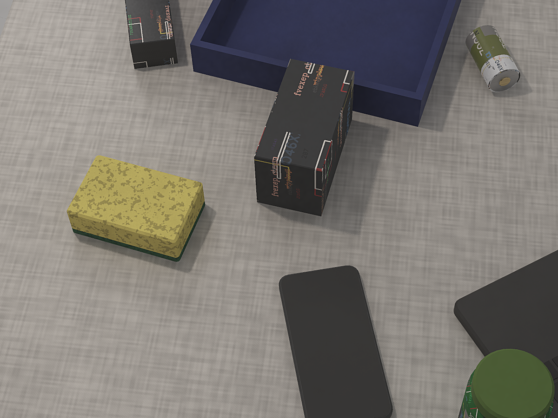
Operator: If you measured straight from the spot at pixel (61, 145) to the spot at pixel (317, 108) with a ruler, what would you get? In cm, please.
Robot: 25.6 centimetres.
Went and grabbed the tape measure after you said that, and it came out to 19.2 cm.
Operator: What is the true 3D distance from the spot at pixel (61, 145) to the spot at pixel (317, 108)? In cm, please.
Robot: 19.2 centimetres.
